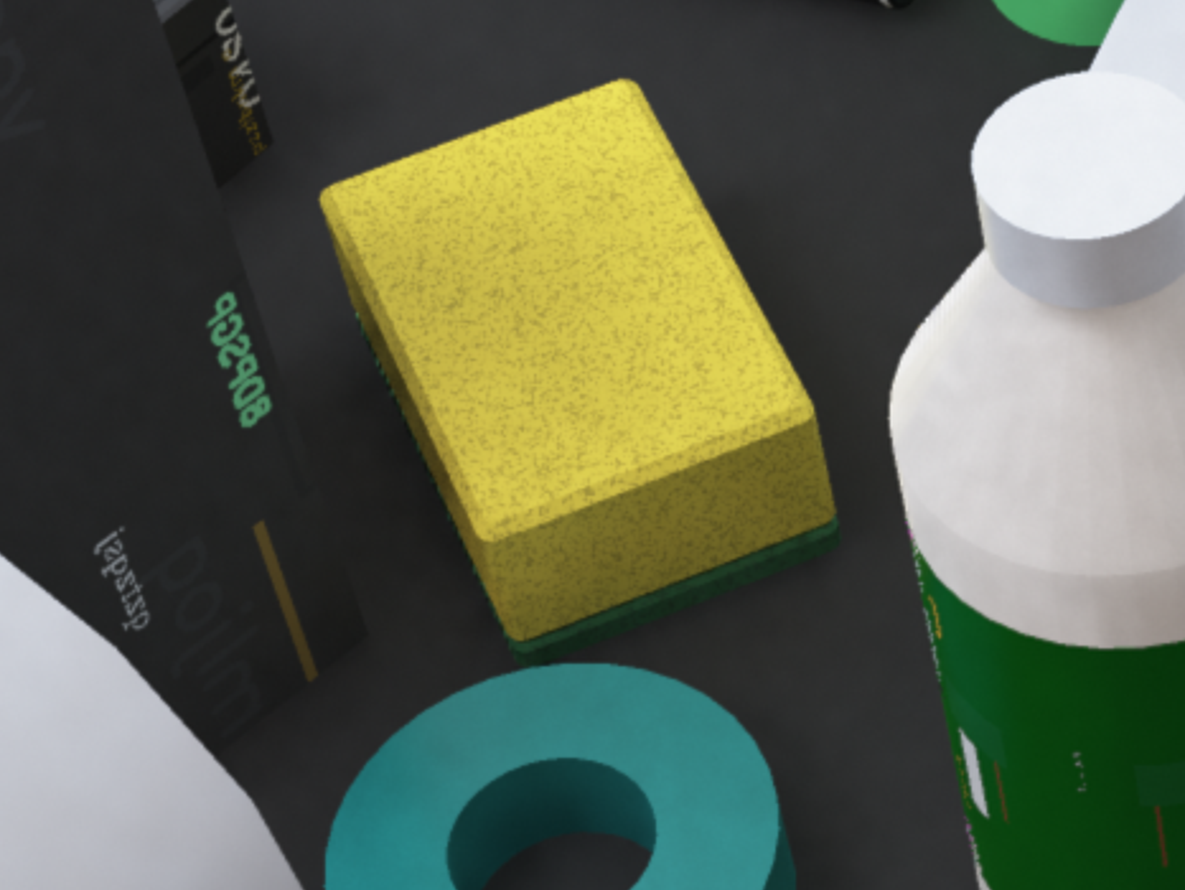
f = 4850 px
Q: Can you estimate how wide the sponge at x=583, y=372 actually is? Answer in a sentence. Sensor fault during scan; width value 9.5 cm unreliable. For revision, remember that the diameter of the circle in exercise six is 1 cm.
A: It measures about 5.9 cm.
